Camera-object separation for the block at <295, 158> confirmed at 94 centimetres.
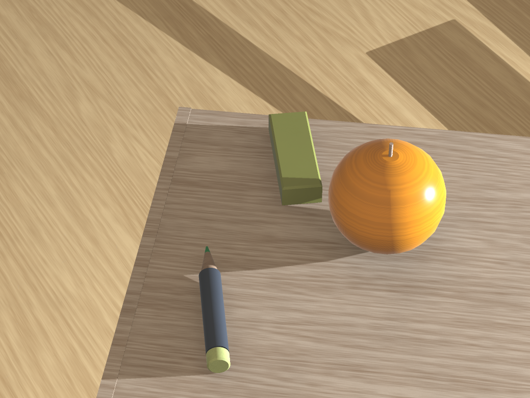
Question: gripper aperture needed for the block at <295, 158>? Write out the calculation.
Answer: Distance from the camera ≈ 94.0 cm, as given
Opposite edges: (274, 161), (315, 154)
Size in the image = √((315 - 274)² + (161 - 154)²) = 42 px
Focal length ≈ 1340 px
True size = distance from the camera × size in the image / focal length = 94.0 × 42 / 1340 = 2.9 cm
